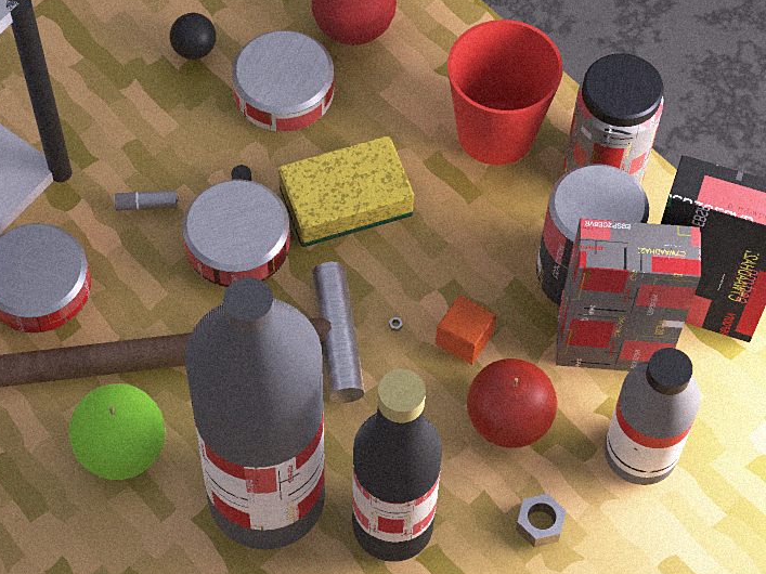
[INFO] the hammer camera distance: 142 cm.
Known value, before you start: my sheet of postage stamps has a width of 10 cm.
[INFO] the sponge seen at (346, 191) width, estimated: 7 cm.
